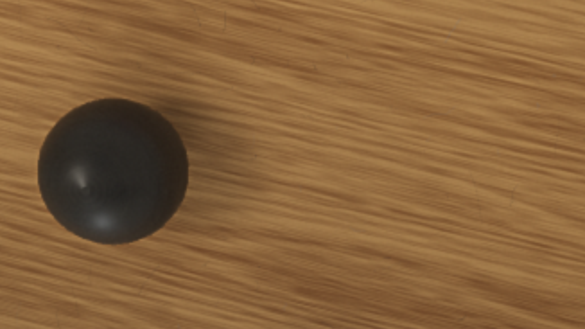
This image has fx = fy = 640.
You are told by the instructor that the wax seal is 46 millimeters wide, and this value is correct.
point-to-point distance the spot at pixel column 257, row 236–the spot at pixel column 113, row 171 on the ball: 56 millimeters
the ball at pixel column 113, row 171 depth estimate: 155 millimeters
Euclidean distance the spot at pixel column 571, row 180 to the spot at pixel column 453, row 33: 55 millimeters
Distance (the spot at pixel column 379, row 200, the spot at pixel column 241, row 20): 66 millimeters
